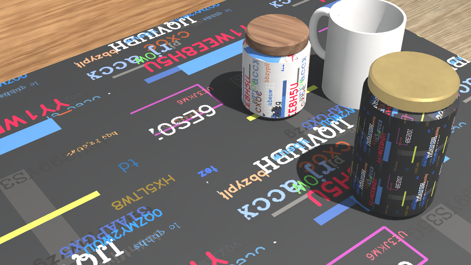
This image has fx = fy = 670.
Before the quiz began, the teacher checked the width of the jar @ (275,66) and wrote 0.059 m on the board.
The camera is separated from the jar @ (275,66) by 0.576 m.
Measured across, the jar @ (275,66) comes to 0.059 m.
